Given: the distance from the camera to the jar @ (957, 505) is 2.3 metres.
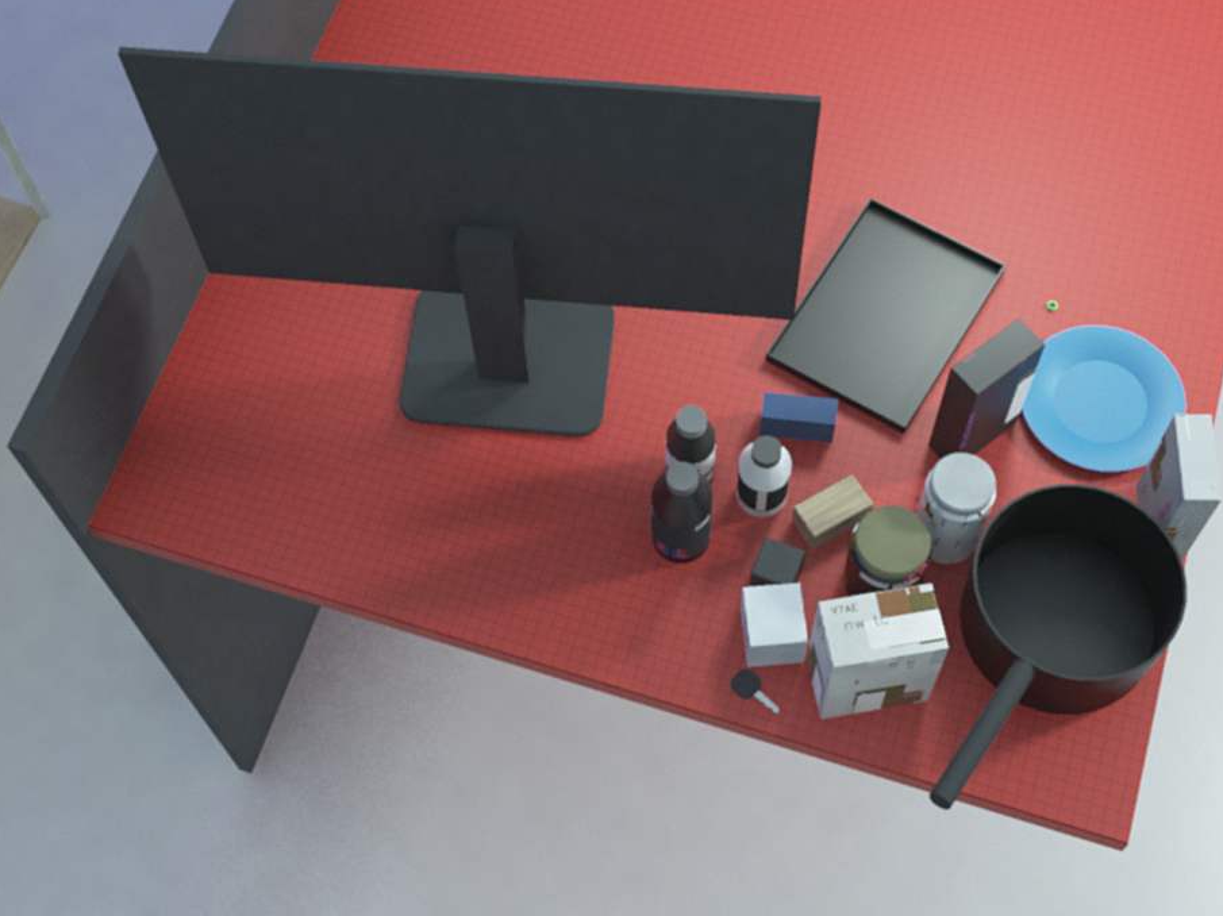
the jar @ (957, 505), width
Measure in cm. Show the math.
Distance ≈ 230.0 cm, as given
Edge pixels: (922, 497), (985, 518)
Size in the image = √((985 - 922)² + (518 - 497)²) = 66 px
Focal length ≈ 1900 px
Physical size = distance × size in the image / focal length = 230.0 × 66 / 1900 = 8.0 cm
